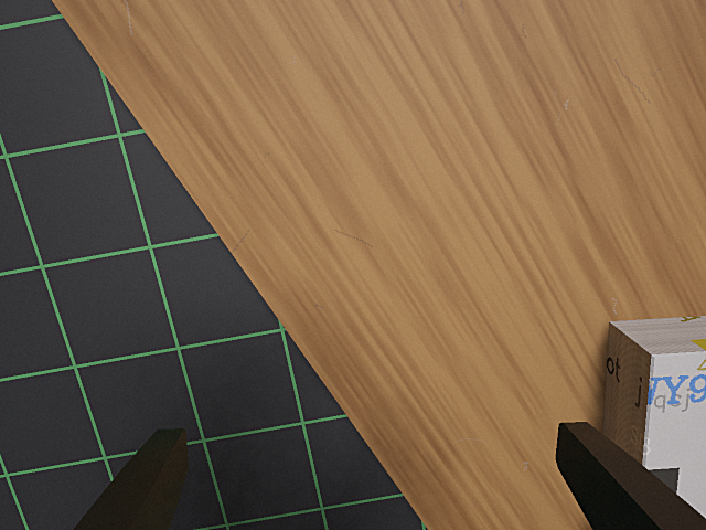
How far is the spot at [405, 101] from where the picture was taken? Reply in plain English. The spot at [405, 101] sits about 22 cm away.
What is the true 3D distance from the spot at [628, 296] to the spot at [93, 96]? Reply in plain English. Around 22.2 cm, point to point.
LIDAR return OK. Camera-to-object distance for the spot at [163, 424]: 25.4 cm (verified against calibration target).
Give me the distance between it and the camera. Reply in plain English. 25.4 cm from the camera.
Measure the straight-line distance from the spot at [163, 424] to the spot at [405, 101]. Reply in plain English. 16.7 cm
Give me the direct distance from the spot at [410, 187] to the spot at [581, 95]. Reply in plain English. Straight line: 7.1 cm.
